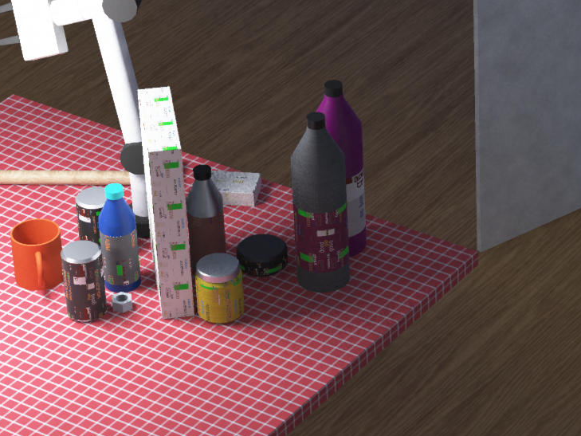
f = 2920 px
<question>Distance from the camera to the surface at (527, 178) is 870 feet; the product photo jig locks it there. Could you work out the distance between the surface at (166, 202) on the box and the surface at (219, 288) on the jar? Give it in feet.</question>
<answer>0.6 feet</answer>
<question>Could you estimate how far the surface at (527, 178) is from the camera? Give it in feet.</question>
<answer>That 870 feet doesn't fit this picture. I'd estimate 21.4 feet.</answer>
